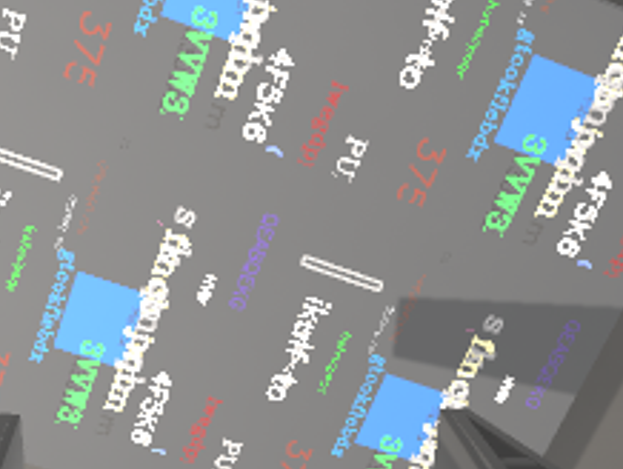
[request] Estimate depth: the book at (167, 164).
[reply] 22.3 cm
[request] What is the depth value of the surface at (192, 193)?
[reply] 22.5 cm
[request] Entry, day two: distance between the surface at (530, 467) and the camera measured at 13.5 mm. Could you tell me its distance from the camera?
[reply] About 13.5 cm, going by the photo. Is 13.5 mm a typo?
